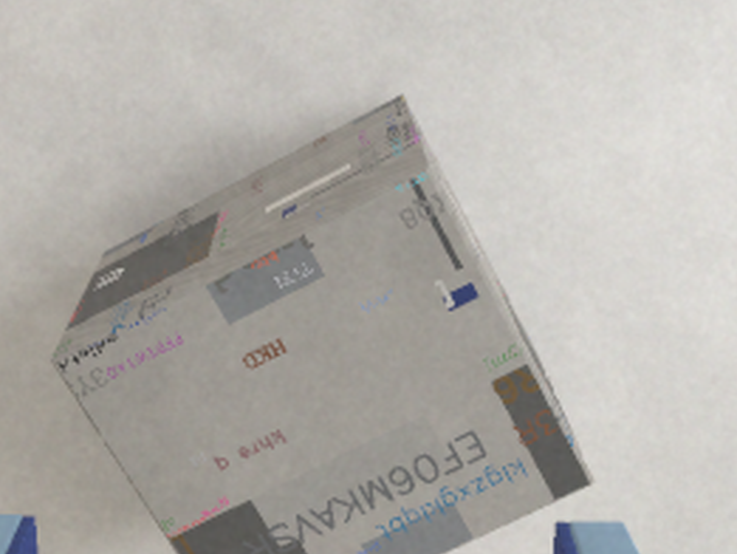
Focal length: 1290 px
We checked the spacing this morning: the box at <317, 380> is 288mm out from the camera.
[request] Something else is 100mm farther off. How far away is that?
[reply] 388mm.
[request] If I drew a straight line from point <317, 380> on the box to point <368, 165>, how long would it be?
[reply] About 51mm.
